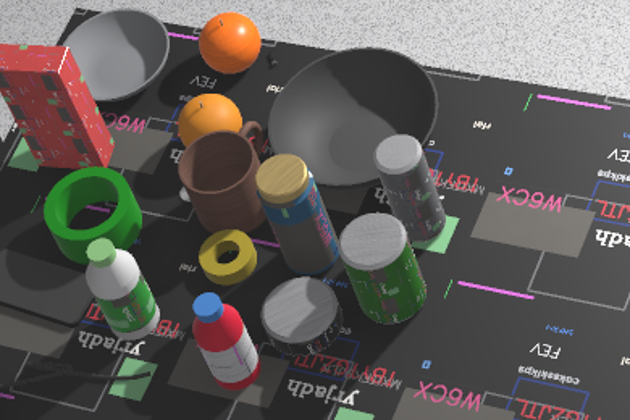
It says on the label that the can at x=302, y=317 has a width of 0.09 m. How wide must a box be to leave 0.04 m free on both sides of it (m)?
0.17 m.

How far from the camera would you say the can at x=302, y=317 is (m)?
3.32 m.

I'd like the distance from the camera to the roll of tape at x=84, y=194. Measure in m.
3.57 m.

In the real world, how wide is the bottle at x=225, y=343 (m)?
0.06 m.

